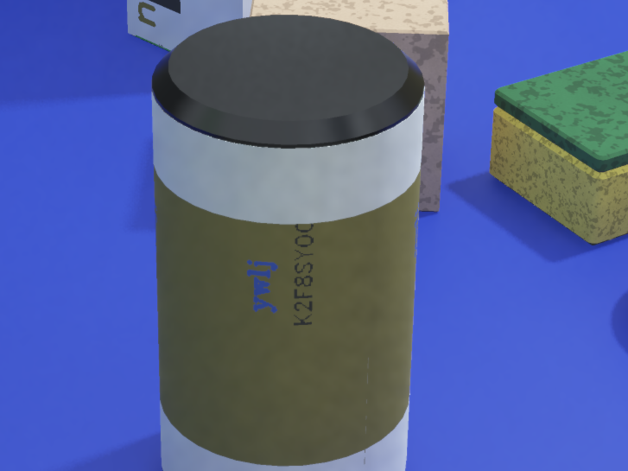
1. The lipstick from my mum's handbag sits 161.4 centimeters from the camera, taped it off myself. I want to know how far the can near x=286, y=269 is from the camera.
47.5 centimeters.
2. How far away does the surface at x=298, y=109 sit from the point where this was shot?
46.5 centimeters.
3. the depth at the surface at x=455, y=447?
55.7 centimeters.
